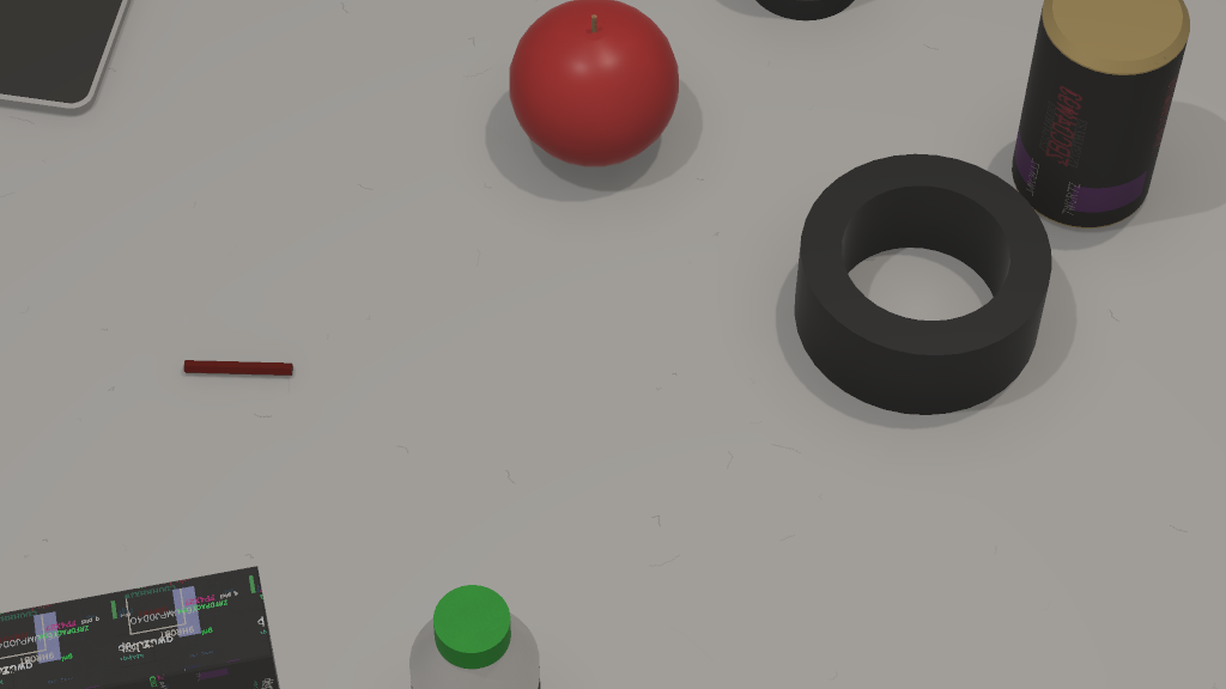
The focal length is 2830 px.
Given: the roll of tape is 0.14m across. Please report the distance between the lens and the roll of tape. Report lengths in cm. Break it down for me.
Real span = 14.0 cm (your figure)
Edges: (799, 258), (1042, 310)
Span in the image = √((1042 − 799)² + (310 − 258)²) = 249 px
Depth = focal length × real span / span in the image = 2830 × 14.0 / 249 = 159.1 cm
